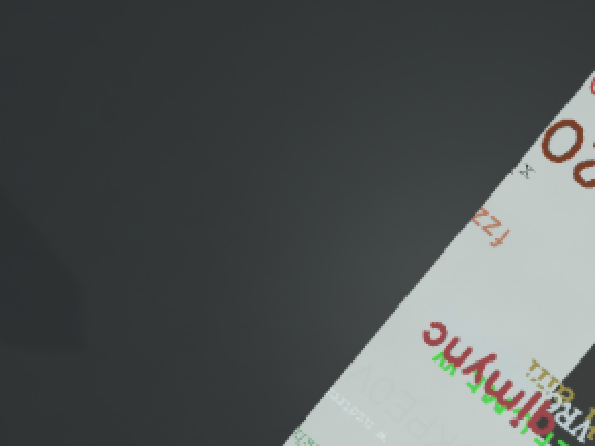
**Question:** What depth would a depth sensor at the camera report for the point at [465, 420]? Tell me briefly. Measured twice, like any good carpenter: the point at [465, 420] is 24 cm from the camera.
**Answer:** 24 cm from the camera.

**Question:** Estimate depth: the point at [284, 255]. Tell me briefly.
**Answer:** That's 24.8 cm.

